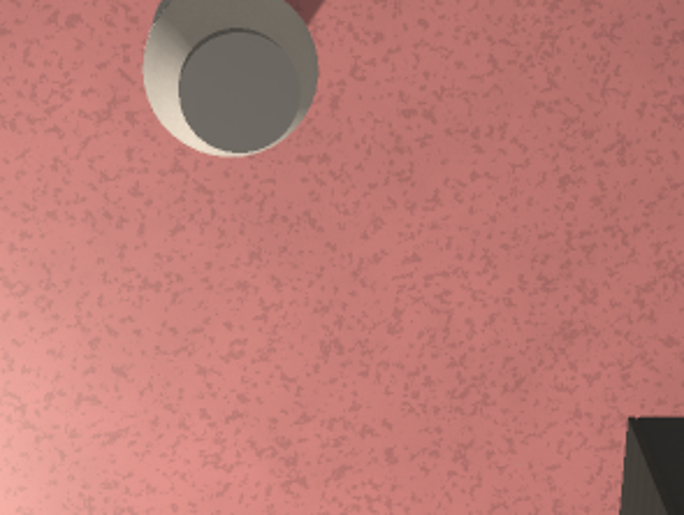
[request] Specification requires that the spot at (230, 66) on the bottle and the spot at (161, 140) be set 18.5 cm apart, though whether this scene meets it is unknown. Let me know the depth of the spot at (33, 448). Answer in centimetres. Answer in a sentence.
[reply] Along the camera's viewing axis, the spot at (33, 448) is 45.5 cm out.
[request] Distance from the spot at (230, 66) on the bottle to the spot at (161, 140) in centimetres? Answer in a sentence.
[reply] The straight-line distance between the spot at (230, 66) on the bottle and the spot at (161, 140) is 15.7 cm.
